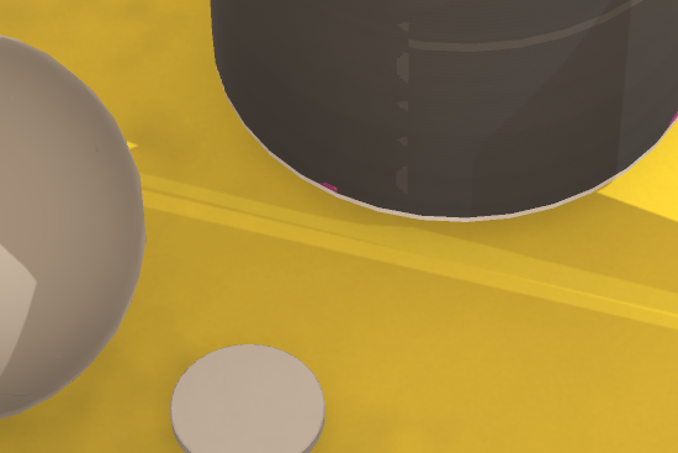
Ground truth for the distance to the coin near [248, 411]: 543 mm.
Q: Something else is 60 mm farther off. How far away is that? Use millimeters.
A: 603 mm.
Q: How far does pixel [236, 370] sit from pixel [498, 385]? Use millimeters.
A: Around 42 mm.
